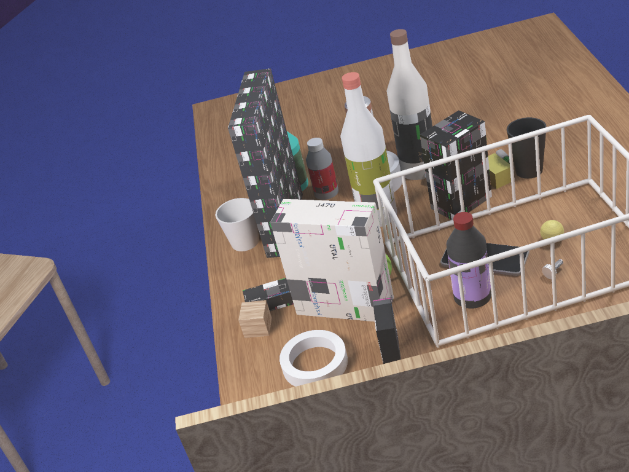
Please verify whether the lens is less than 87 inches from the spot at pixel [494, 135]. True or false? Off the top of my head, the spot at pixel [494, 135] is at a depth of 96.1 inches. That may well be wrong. true
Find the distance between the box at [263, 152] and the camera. roughly 60.8 inches
